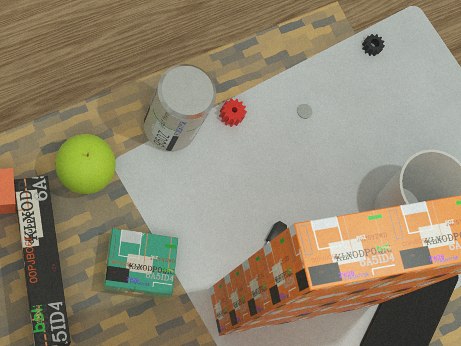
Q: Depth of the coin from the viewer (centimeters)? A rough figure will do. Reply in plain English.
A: Approximately 112 centimeters.
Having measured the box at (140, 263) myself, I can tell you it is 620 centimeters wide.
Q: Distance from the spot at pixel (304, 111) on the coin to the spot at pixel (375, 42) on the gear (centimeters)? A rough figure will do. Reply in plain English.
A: approx 14 centimeters
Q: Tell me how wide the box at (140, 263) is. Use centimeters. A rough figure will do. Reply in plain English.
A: Roughly 8 centimeters. The 620 centimeters figure must have the wrong number or unit.
